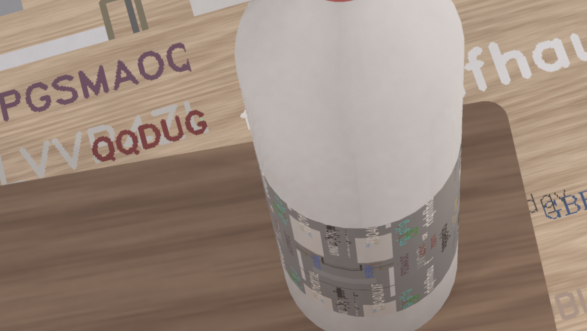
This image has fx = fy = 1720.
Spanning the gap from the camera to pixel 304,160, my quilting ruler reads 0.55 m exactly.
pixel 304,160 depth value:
0.55 m.
